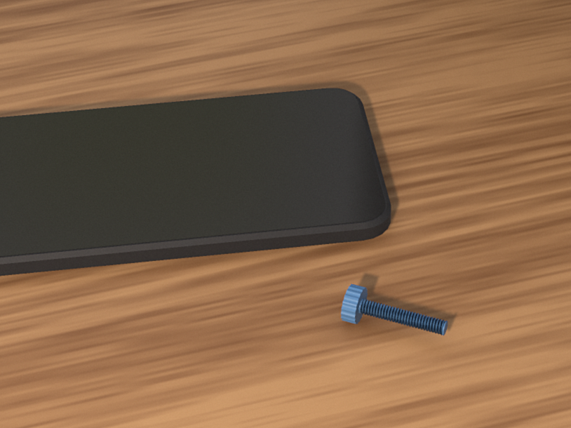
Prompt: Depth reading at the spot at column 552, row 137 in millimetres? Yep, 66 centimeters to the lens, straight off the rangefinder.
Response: 660 millimetres

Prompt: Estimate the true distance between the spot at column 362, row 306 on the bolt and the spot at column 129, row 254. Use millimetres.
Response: 84 millimetres

